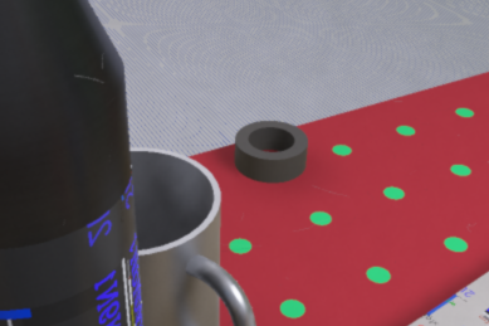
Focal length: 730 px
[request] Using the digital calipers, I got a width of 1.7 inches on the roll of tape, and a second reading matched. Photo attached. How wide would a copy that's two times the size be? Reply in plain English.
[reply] That would be 3.4 inches.
